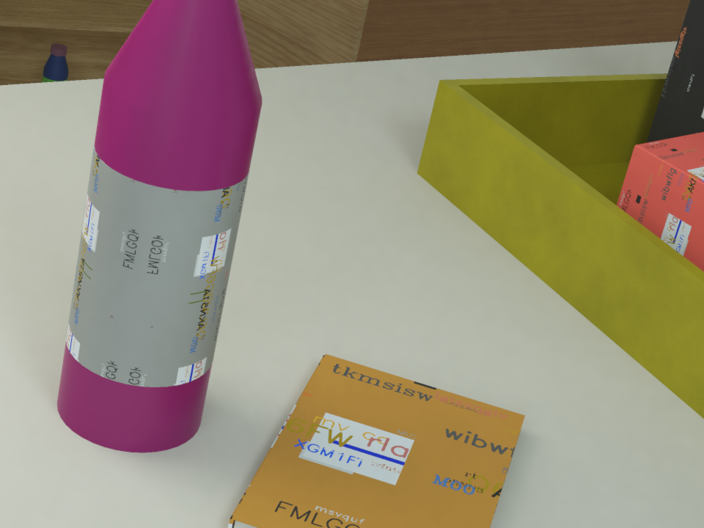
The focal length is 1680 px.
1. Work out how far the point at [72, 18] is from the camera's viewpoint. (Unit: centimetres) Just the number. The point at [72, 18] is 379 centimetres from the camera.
379
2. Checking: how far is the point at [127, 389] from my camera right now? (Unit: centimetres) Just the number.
103.3
